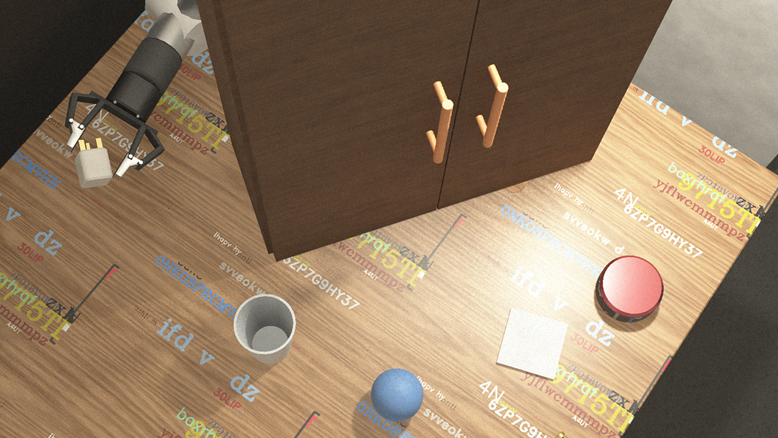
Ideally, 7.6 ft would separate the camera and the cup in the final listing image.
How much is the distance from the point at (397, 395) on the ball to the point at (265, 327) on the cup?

approx 0.7 ft

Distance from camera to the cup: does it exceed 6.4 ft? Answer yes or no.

No

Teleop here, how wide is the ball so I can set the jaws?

It's about 0.2 ft across.

